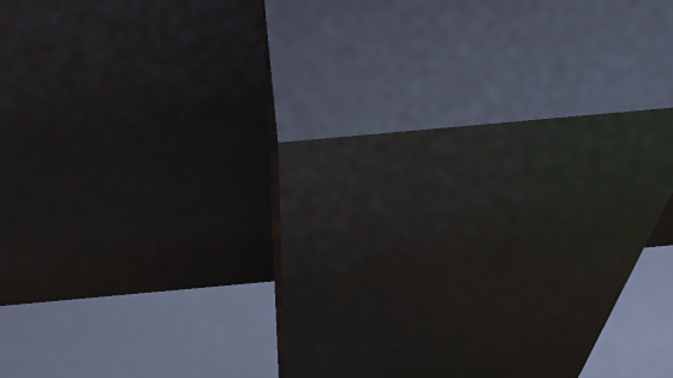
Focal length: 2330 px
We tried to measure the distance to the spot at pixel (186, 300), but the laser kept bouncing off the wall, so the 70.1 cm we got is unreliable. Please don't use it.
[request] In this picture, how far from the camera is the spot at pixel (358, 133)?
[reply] 28.9 cm
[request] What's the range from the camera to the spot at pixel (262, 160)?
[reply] 38 cm
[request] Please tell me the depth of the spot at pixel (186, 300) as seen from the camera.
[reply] 56.1 cm
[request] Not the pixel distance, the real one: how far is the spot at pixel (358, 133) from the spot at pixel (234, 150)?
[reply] 8.6 cm
